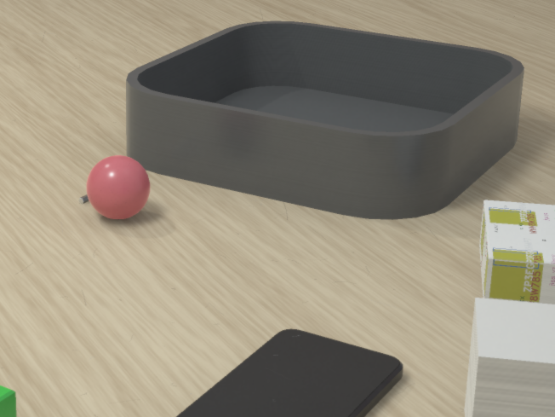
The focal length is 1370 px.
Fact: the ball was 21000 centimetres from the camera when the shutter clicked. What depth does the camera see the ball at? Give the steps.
21000 centimetres can't be right, so I'll go by the picture.
True size ≈ 3.9 cm
Edge pixels: (86, 187), (149, 187)
Apparent size = 149 - 86 = 63 px
Depth = focal length * true size / apparent size = 1370 * 3.9 / 63 = 84.8 cm
